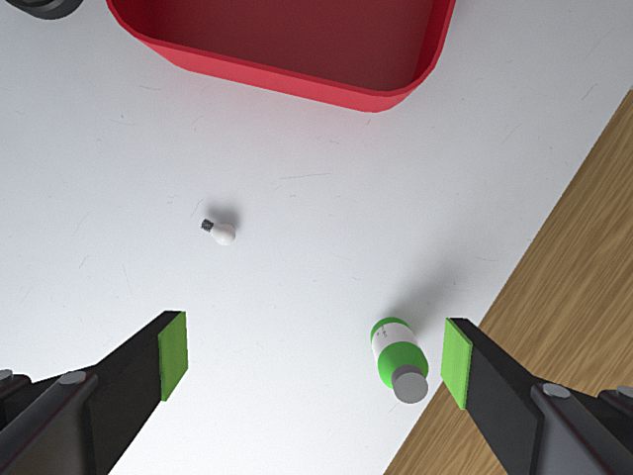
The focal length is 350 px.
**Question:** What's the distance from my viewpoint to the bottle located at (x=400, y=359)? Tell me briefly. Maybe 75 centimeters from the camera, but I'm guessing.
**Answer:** It's about 31.8 centimeters away.

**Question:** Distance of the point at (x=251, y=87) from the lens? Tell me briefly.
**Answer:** The camera is 35.1 centimeters from the point at (x=251, y=87).

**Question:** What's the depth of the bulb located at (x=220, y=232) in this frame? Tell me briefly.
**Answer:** 35.9 centimeters from the camera.

